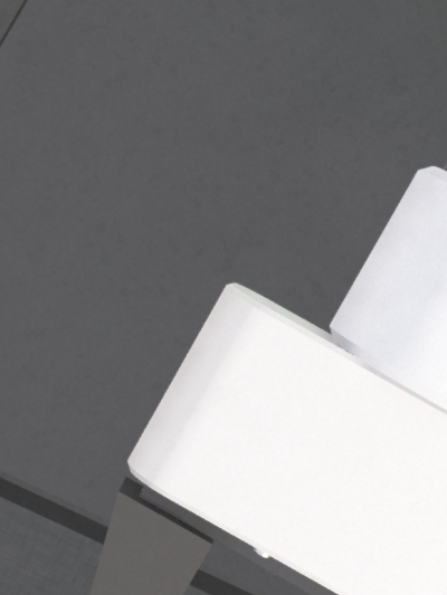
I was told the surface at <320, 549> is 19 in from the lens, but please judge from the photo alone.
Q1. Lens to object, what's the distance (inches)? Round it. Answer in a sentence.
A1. That's 21 in.

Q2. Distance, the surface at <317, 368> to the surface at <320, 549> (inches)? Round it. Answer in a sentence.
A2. I get 2 in.

